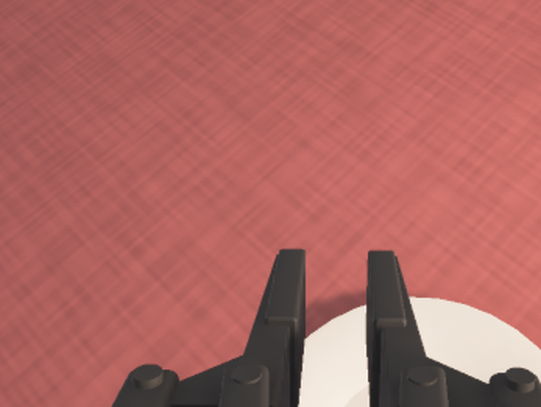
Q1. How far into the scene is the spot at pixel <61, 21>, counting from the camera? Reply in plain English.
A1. About 22 in from the camera.

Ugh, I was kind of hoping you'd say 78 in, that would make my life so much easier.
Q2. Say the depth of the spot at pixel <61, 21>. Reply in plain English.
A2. That's 22 in.

